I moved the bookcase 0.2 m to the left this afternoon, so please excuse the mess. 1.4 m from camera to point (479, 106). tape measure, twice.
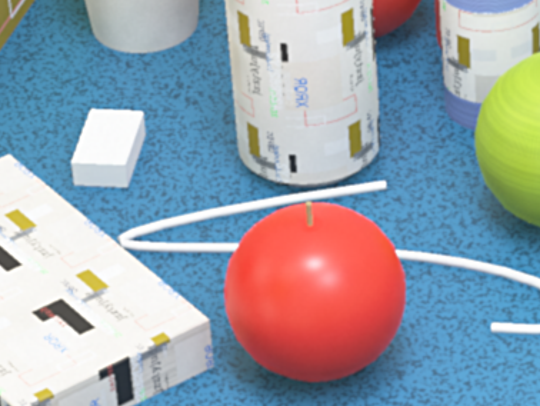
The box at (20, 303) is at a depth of 1.3 m.
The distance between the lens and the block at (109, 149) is 1.4 m.
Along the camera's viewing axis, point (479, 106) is 1.4 m out.
